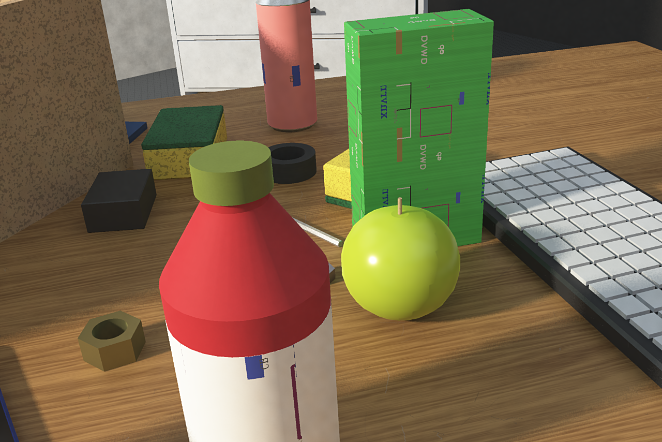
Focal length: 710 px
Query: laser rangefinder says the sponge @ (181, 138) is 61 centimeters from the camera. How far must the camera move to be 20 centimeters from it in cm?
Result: 41 centimeters
